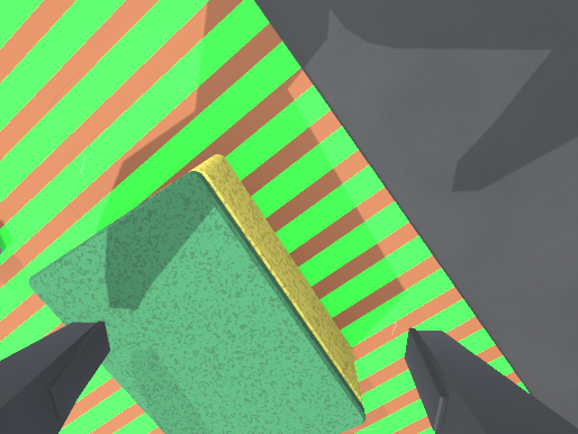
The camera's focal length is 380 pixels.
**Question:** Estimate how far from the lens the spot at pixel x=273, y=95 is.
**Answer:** 13.7 centimeters.

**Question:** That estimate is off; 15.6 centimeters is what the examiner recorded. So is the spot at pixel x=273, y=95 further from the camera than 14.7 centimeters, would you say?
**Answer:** Yep.

